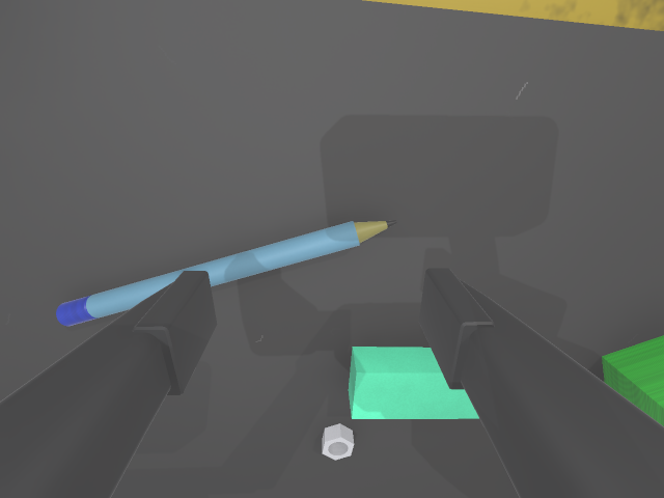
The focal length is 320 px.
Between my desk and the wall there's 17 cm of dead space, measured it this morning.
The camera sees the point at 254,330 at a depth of 15.1 cm.
